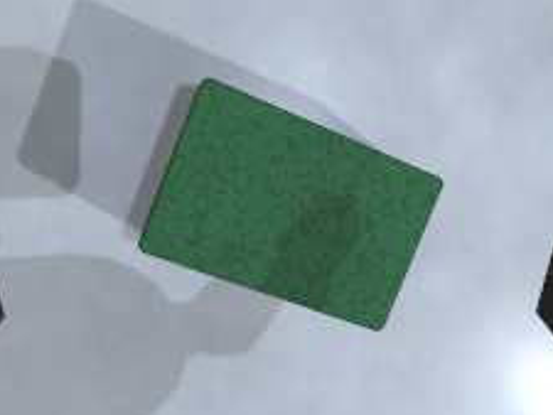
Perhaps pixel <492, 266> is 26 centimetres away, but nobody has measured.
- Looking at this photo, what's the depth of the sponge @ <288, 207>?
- ~16.1 centimetres
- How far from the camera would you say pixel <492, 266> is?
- ~21.4 centimetres
